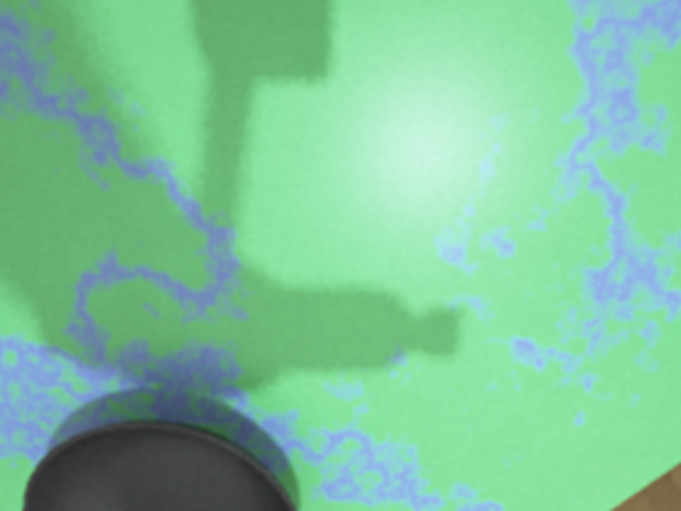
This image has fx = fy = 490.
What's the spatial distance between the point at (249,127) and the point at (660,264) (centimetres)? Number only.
19.6
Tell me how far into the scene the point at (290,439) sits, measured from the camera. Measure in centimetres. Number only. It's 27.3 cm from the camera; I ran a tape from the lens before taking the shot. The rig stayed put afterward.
27.3
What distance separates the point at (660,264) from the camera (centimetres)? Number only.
23.4
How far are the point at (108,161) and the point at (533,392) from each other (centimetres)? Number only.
24.3
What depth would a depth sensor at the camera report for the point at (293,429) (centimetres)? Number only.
27.1
